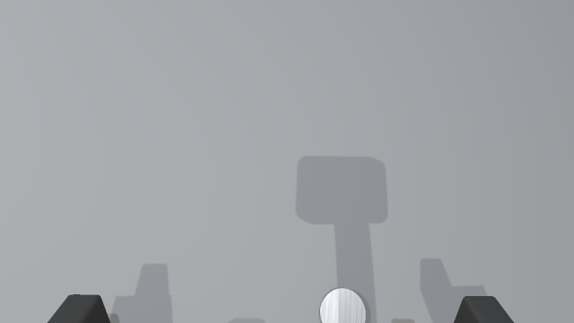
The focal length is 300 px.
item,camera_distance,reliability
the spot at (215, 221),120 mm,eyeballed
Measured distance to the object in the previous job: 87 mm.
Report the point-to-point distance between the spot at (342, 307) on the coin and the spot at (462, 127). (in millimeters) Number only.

111

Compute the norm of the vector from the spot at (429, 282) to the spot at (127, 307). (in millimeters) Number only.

124

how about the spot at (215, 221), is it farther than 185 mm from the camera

No

